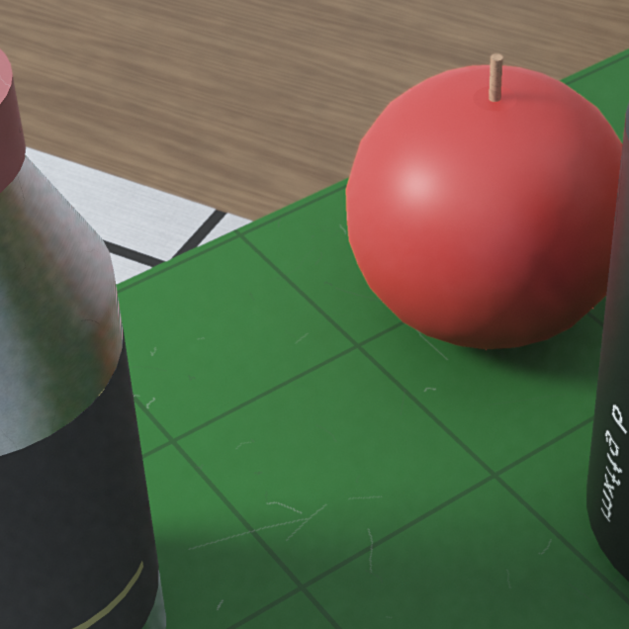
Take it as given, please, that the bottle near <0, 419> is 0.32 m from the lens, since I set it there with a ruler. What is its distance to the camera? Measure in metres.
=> 0.32
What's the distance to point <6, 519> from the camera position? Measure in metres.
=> 0.34
